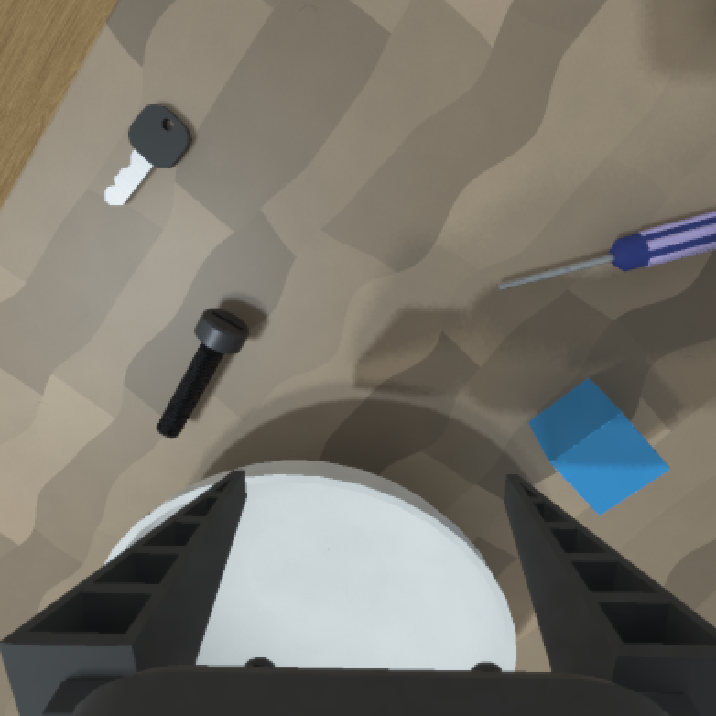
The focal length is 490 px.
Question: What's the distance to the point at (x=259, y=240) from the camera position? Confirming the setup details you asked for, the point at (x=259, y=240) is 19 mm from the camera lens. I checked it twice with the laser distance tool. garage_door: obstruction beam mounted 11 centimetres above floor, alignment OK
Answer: That 19 mm doesn't fit this picture. I'd estimate 18.6 centimetres.

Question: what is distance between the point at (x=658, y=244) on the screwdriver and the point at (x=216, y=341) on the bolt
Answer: approximately 15.9 centimetres

